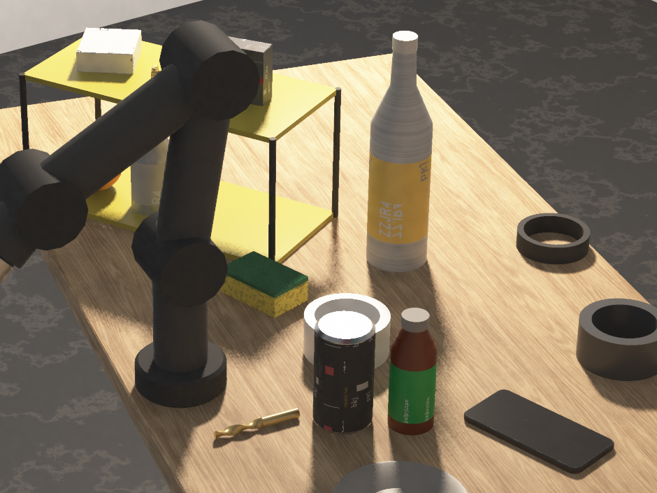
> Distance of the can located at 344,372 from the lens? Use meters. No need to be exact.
2.3 meters
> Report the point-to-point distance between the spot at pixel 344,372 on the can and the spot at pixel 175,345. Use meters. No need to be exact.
0.2 meters
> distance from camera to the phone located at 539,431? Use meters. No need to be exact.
2.3 meters
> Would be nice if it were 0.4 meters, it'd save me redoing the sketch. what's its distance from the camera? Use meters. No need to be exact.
2.3 meters
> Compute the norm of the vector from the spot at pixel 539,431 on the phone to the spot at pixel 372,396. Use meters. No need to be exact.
0.2 meters
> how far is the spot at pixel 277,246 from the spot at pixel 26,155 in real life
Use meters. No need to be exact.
0.5 meters
